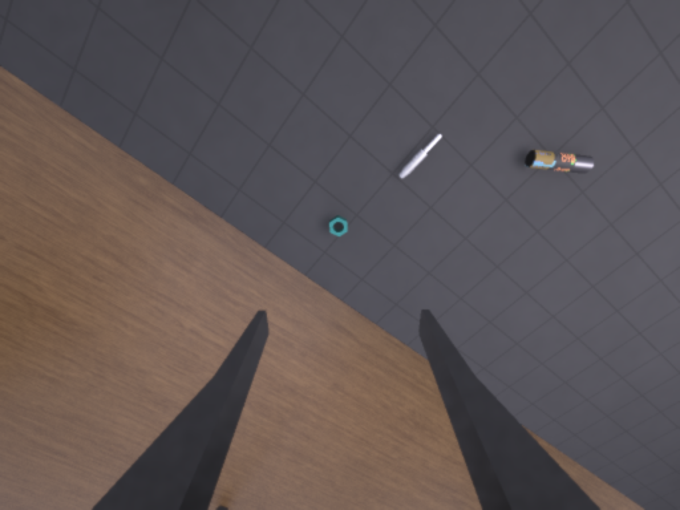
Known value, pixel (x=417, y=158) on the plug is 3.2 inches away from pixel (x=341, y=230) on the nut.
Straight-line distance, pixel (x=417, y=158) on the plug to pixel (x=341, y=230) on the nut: 3.2 inches.
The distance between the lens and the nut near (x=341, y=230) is 9.7 inches.
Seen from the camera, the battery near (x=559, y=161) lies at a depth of 8.5 inches.
